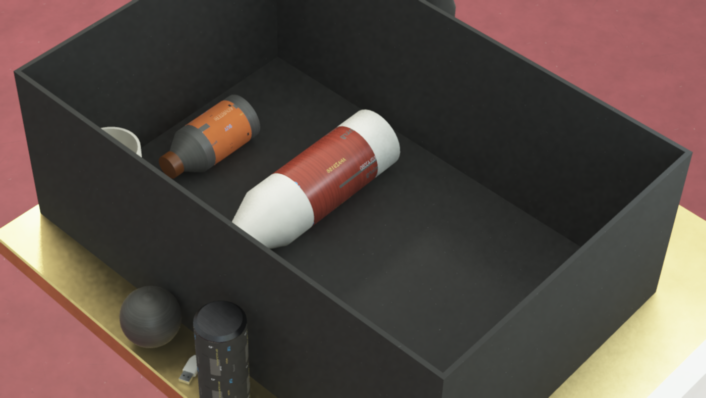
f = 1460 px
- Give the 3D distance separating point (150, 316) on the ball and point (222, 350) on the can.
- About 0.13 m.
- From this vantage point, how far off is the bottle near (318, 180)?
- I'd say 1.67 m.
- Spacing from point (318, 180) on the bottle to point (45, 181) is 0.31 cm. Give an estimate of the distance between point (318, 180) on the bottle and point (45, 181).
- Roughly 0.31 m. The 0.31 cm figure must have the wrong number or unit.
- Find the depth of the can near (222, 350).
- About 1.44 m from the camera.
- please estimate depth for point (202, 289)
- 1.53 m or so.
